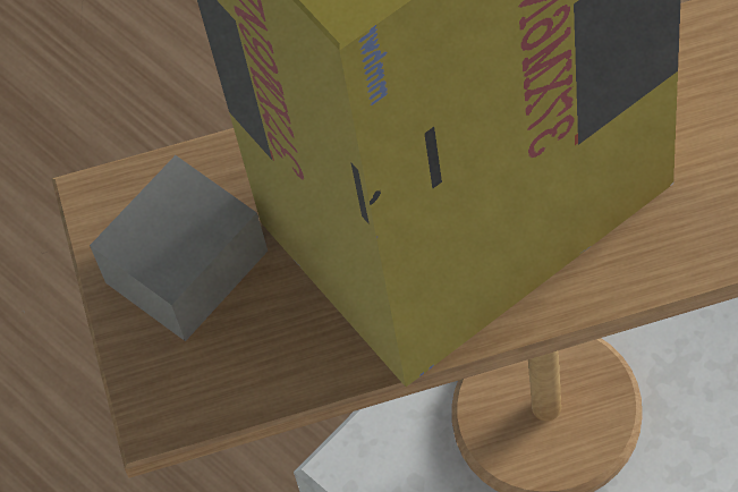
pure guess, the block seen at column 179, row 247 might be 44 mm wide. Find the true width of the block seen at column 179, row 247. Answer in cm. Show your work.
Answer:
Depth ≈ 65.3 cm
Edges: (130, 300), (229, 192)
Size in the image = sqrt((229 - 130)^2 + (300 - 192)^2) = 147 px
Focal length ≈ 2490 px
Real size = depth * size in the image / focal length = 65.3 * 147 / 2490 = 3.9 cm
